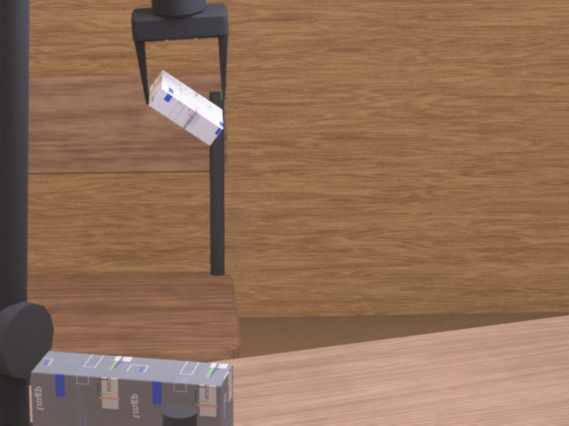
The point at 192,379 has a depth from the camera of 1.8 metres.
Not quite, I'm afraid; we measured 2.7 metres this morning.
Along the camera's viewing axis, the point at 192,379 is 2.7 metres out.
